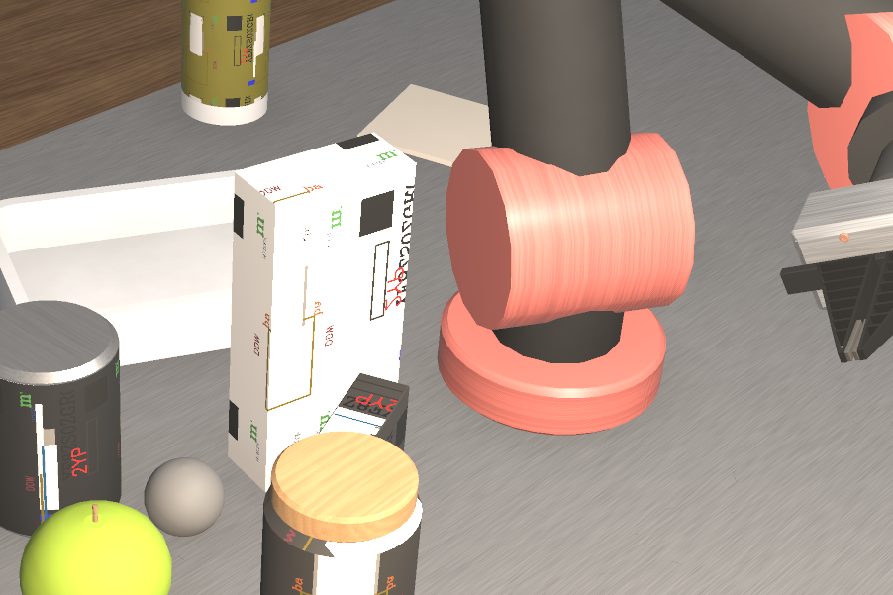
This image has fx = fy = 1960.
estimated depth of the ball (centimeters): 104.1
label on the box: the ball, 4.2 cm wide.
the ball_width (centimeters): 4.2
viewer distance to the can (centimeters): 100.4
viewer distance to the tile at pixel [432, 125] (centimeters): 148.2
